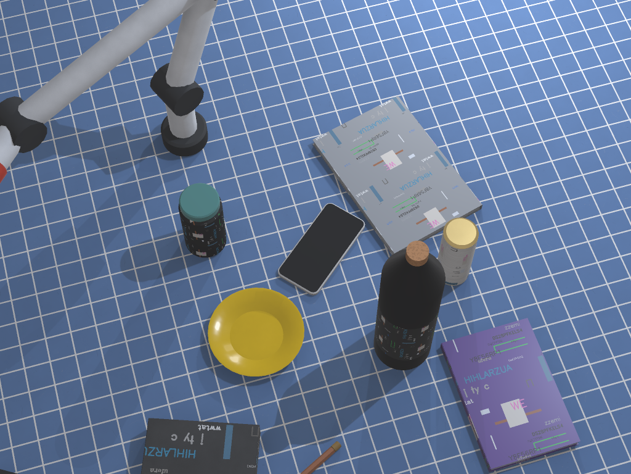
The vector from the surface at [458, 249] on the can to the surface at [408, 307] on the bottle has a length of 0.19 m.
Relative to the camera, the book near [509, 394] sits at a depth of 1.79 m.
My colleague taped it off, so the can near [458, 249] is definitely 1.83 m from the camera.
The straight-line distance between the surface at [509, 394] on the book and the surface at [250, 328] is 0.42 m.
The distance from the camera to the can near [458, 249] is 1.83 m.
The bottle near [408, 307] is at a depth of 1.67 m.
